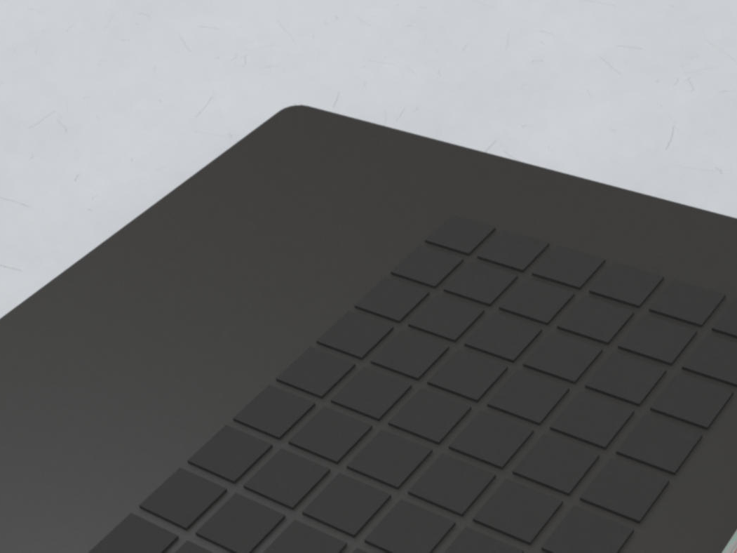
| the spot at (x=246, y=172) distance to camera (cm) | 50 |
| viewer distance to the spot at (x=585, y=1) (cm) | 60.8 |
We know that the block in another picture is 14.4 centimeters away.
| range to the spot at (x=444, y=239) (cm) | 45.3 |
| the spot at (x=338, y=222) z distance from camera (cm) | 46.9 |
